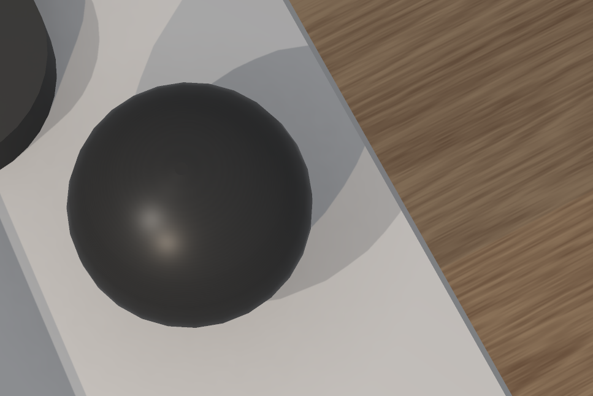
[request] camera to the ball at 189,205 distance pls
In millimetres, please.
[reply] 461mm or so.
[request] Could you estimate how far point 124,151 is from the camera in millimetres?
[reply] Point 124,151 sits about 468mm away.
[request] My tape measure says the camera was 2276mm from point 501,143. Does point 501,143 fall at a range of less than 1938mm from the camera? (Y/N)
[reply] N
